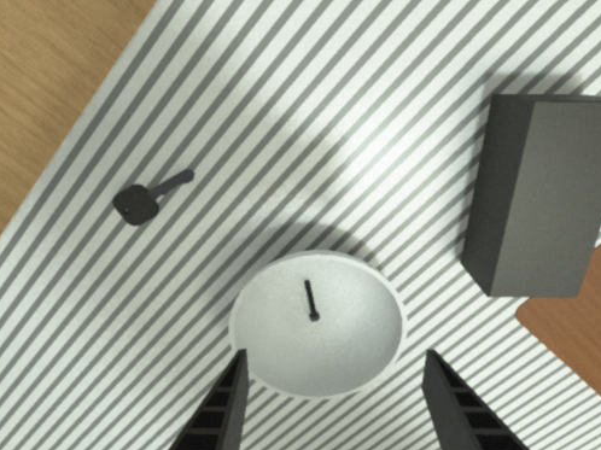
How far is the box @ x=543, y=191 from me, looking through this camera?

approx. 185 millimeters

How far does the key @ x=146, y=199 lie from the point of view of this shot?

approx. 227 millimeters

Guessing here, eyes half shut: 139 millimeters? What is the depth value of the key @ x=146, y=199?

approx. 227 millimeters

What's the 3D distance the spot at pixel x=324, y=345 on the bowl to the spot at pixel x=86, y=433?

approx. 212 millimeters

